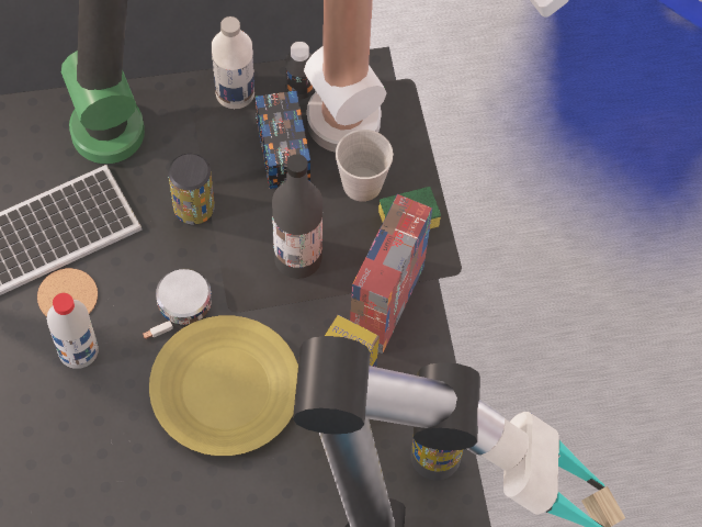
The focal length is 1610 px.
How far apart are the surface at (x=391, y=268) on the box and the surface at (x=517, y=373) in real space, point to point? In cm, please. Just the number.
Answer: 115
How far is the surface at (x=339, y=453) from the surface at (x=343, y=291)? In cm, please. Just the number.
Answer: 67
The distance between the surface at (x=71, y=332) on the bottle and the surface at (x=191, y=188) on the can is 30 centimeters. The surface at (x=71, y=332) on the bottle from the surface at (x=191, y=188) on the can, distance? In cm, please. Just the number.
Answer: 30
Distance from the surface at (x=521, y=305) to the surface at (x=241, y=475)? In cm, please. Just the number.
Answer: 125
